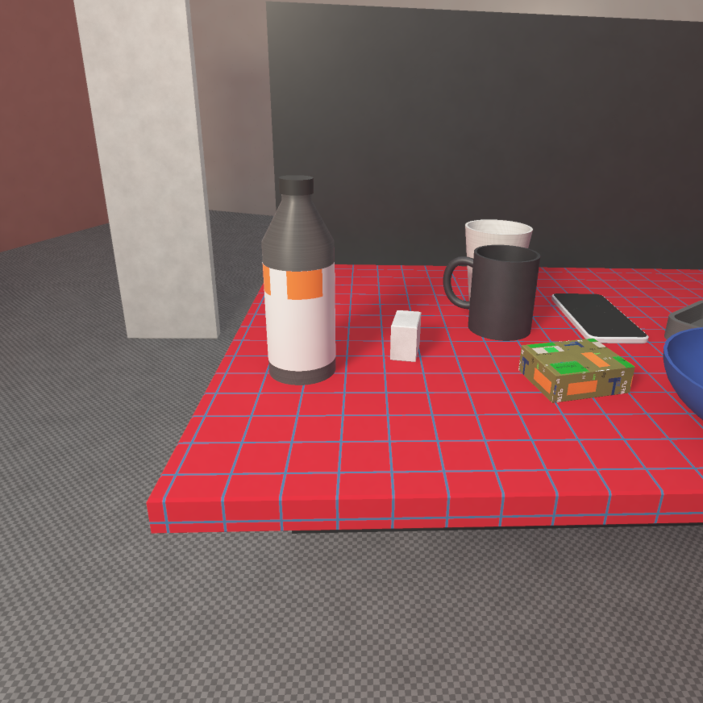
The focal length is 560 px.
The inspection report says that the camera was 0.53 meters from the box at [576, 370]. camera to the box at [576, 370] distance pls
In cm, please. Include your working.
Distance from the camera = 53.0 cm (from the question)
There's nothing to calculate: the depth is 53.0 cm.
